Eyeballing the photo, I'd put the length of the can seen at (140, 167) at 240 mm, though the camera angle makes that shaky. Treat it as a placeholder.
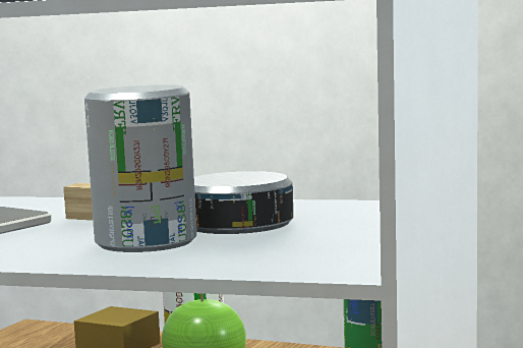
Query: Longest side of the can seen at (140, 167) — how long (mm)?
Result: around 114 mm
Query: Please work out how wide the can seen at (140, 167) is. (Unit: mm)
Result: around 72 mm
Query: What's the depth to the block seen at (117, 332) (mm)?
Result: around 1280 mm
